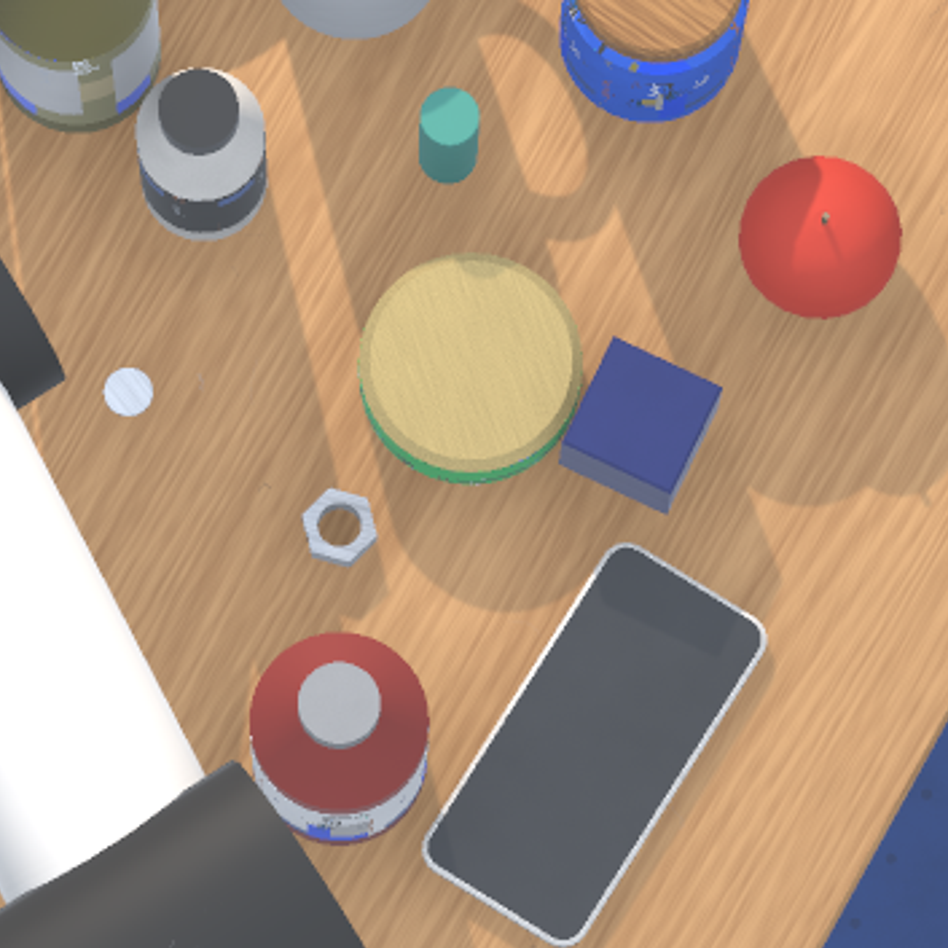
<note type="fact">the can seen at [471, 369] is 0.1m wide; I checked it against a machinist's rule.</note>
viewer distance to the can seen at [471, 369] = 3.64m
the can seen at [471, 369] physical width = 0.1m
